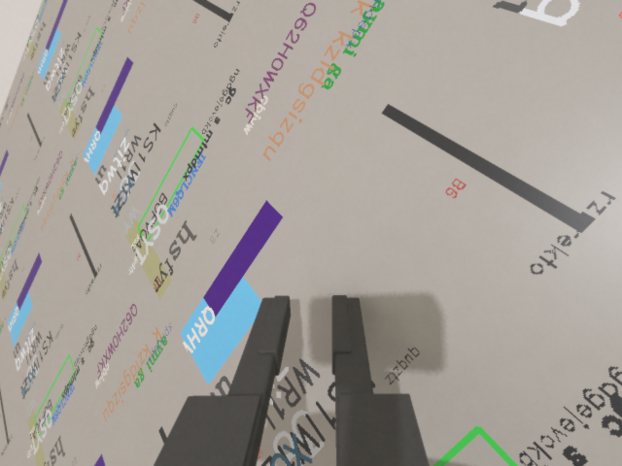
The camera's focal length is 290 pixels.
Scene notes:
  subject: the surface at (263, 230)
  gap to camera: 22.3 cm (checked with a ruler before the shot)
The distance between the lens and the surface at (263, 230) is 22.3 cm.
